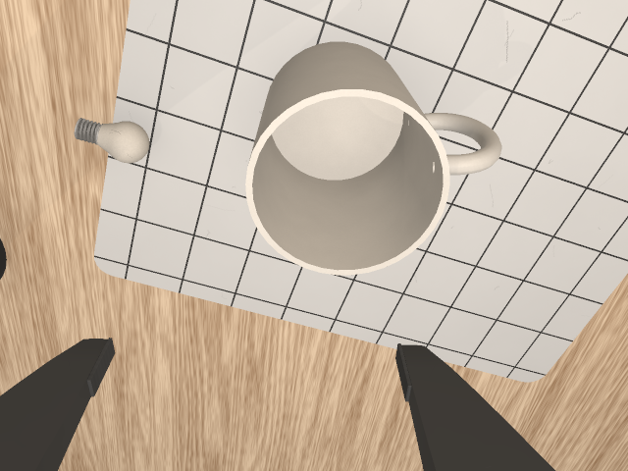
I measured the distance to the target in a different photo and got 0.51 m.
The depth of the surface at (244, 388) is 0.443 m.
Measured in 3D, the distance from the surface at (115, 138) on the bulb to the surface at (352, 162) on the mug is 0.149 m.
